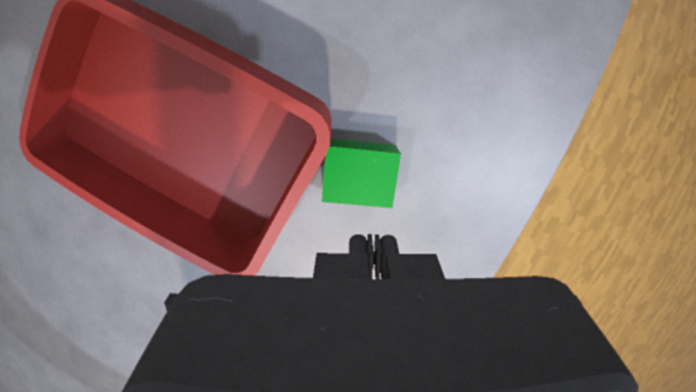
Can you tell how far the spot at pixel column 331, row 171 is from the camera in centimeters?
26 cm
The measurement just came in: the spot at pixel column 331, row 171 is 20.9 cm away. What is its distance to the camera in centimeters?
20.9 cm
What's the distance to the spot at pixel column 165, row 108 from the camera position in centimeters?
21 cm
